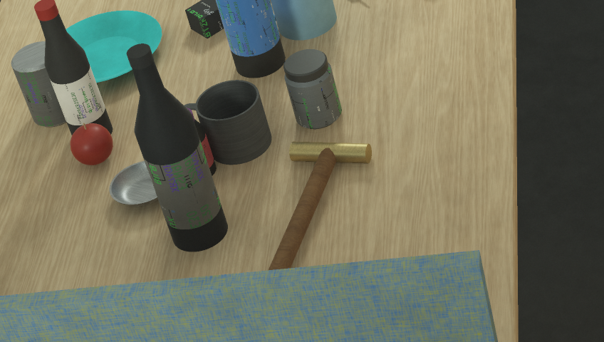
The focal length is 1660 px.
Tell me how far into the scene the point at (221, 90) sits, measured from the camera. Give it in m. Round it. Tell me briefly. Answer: The depth is 2.3 m.
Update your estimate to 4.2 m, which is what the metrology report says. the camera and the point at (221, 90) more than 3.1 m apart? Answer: Yep.
